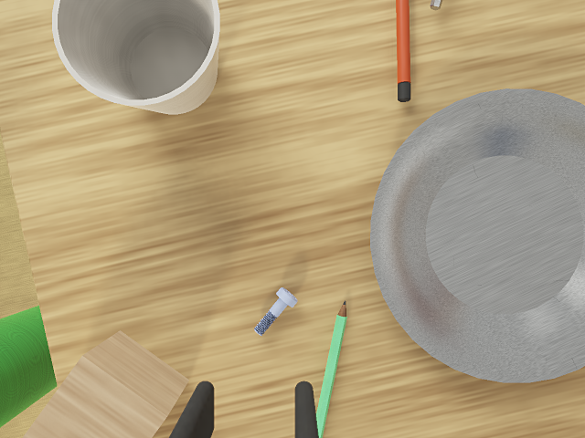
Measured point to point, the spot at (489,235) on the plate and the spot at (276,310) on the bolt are 15.9 centimetres apart.
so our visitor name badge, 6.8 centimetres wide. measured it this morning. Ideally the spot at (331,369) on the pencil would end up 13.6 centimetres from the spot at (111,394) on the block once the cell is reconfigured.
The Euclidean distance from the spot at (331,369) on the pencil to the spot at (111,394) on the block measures 14.3 centimetres.
